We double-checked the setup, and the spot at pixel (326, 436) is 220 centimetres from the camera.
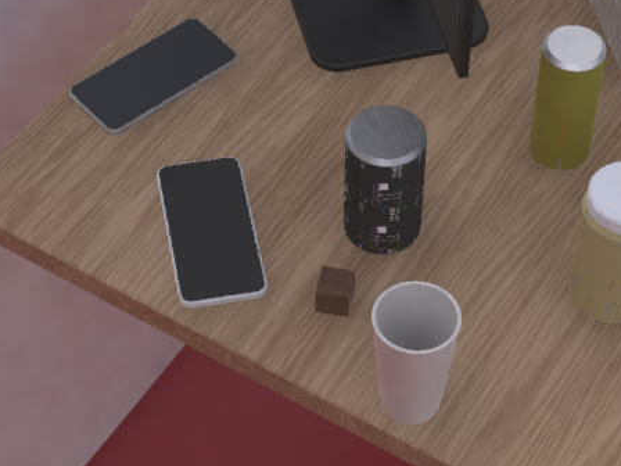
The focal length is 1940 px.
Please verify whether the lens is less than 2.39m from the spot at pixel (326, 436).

yes

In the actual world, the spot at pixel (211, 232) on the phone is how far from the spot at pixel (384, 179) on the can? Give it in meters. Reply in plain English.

Straight-line distance, the spot at pixel (211, 232) on the phone to the spot at pixel (384, 179) on the can: 0.15m.

